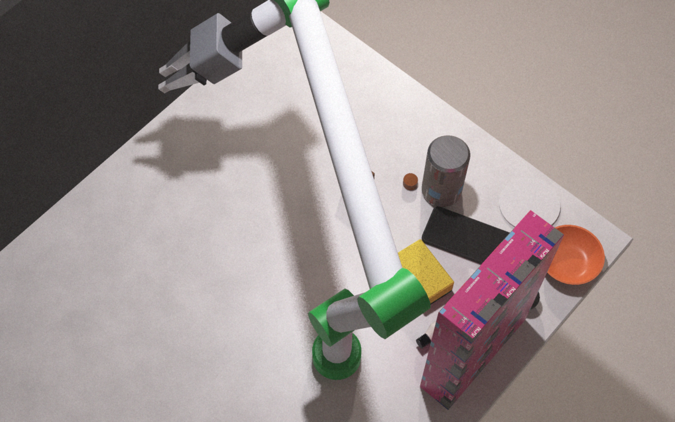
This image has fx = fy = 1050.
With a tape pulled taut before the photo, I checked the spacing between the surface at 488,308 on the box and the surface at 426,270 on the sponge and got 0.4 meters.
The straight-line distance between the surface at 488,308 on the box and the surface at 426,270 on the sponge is 0.4 meters.
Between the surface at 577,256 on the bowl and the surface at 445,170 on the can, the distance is 0.3 meters.
